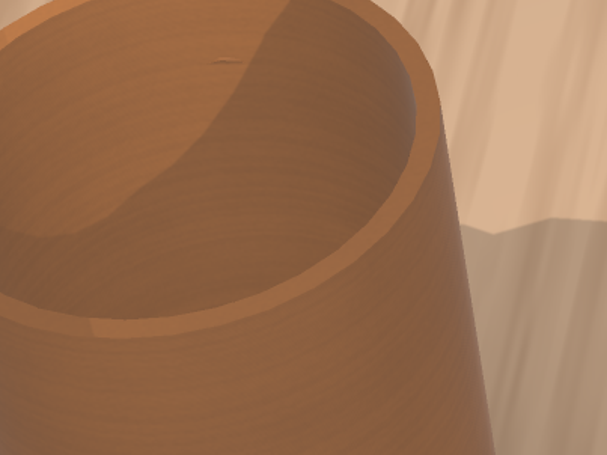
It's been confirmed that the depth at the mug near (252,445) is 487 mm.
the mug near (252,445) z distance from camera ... 487 mm.
